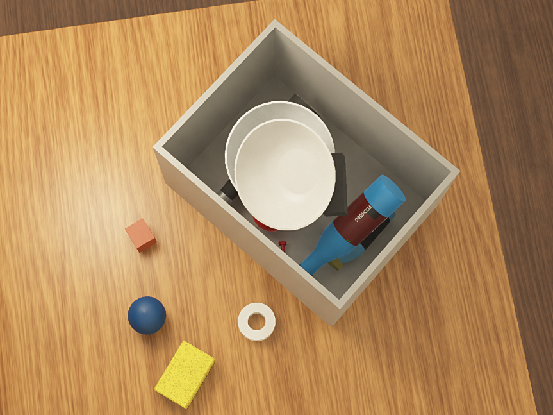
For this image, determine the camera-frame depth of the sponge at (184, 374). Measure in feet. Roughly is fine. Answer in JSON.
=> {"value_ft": 6}
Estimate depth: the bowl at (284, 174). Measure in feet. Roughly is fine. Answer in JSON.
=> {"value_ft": 6}
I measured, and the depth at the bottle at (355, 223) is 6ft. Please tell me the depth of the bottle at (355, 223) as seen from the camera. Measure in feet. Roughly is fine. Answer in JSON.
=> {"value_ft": 6}
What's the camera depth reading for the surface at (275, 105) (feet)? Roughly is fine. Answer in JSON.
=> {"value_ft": 6}
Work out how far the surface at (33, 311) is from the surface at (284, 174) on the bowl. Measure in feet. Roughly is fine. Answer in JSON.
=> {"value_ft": 2}
